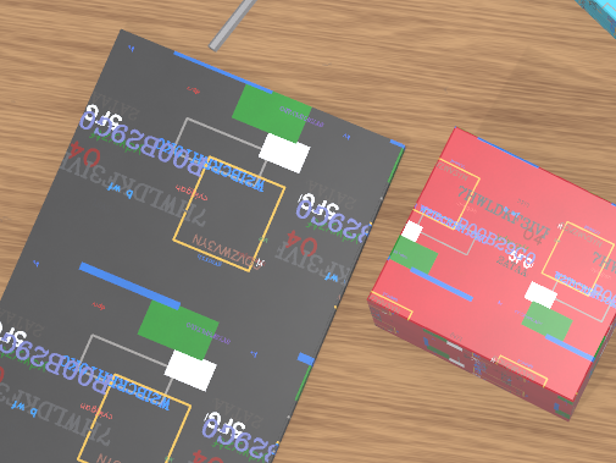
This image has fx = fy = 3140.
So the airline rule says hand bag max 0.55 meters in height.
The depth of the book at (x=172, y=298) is 1.51 meters.
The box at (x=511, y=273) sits 1.41 meters from the camera.
